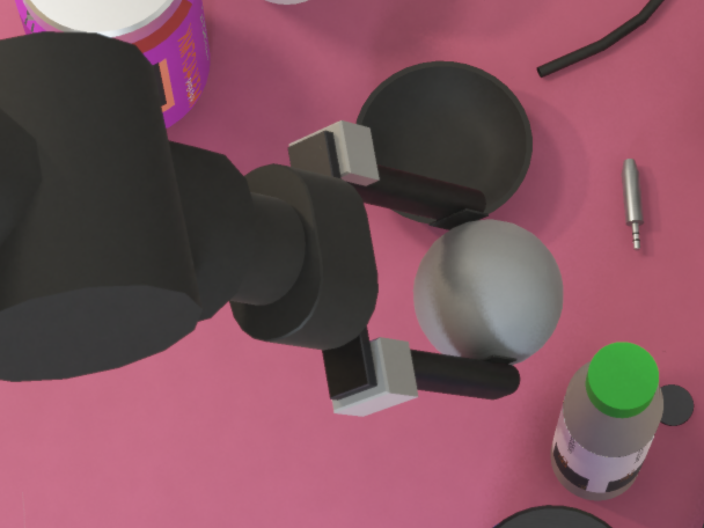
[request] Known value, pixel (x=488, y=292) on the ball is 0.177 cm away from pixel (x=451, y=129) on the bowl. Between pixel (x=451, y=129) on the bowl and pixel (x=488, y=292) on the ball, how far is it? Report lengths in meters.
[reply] 0.177 cm can't be right. It looks like about 0.177 m.
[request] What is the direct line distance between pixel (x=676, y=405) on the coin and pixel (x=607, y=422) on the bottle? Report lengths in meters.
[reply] 0.119 m.
